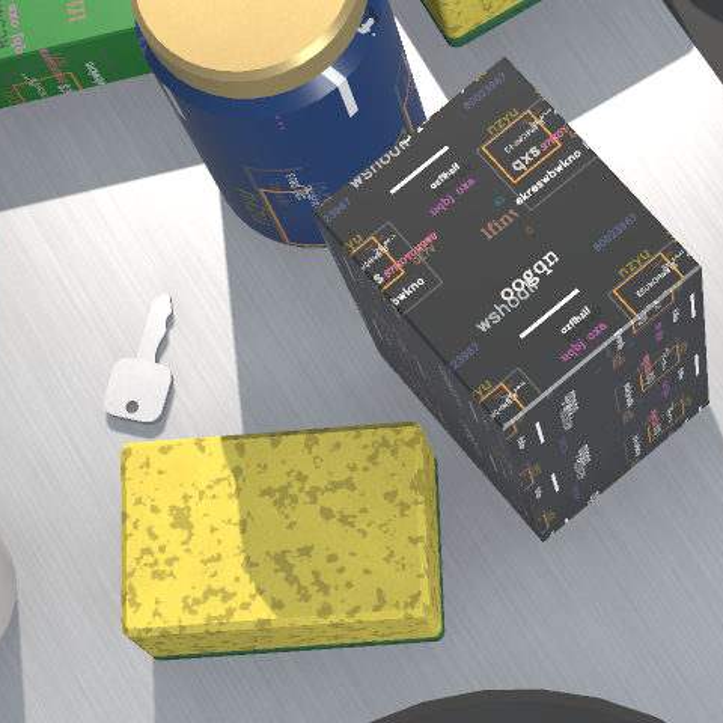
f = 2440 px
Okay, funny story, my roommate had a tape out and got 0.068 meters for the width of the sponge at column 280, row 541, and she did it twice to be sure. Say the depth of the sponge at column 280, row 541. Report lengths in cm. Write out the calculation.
Physical size = 6.8 cm, as given
Edge pixels: (121, 552), (438, 530)
Size in the image = sqrt((438 - 121)**2 + (552 - 530)**2) = 318 px
Distance from the camera = focal length * physical size / size in the image = 2440 * 6.8 / 318 = 52.2 cm
